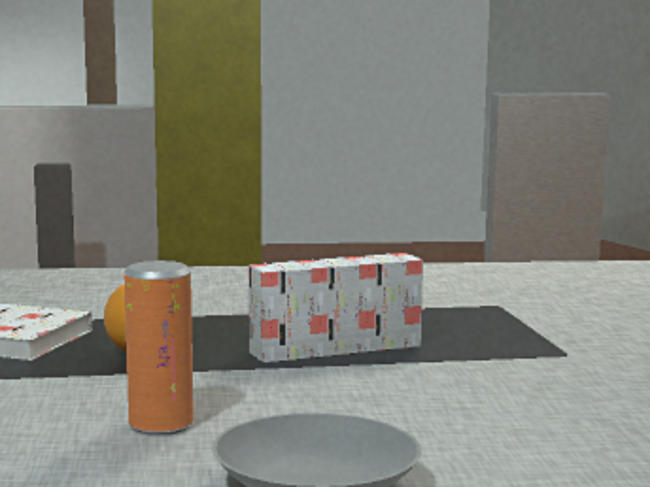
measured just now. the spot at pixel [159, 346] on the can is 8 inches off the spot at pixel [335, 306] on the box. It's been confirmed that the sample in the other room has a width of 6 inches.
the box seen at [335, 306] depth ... 33 inches
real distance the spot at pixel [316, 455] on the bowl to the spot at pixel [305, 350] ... 8 inches
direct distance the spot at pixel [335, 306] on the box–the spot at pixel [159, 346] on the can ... 8 inches
